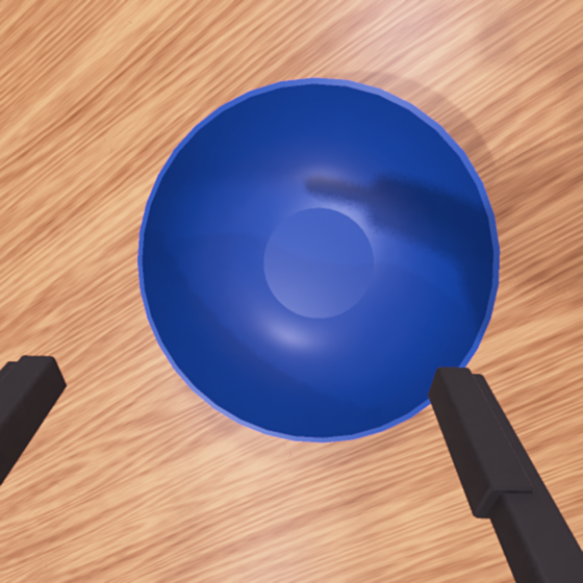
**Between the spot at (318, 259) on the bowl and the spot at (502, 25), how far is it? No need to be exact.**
Roughly 19 centimeters

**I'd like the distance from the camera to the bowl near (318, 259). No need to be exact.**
Roughly 27 centimeters

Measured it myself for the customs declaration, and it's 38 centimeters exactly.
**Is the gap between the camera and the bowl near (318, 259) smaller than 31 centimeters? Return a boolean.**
False

